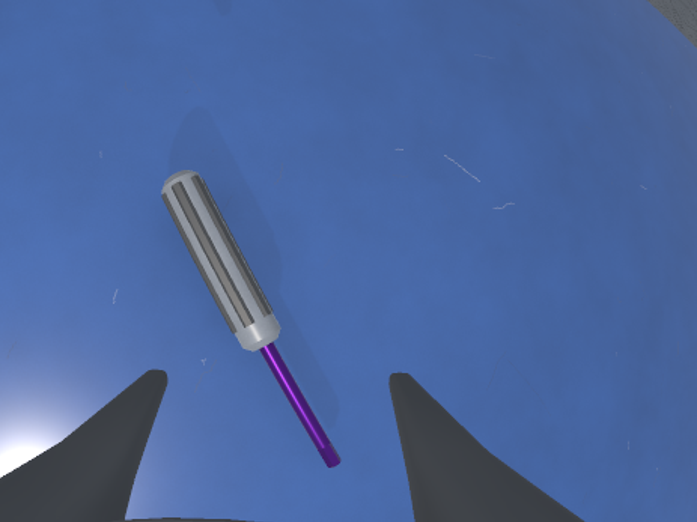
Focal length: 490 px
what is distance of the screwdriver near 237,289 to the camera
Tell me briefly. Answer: Roughly 18.4 centimetres.
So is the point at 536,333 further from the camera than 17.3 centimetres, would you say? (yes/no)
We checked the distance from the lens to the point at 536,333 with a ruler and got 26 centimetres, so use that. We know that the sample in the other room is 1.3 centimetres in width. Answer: Yes
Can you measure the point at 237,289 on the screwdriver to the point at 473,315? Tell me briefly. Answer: I get 12.4 centimetres.
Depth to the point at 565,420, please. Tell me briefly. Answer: It's 25.8 centimetres away.
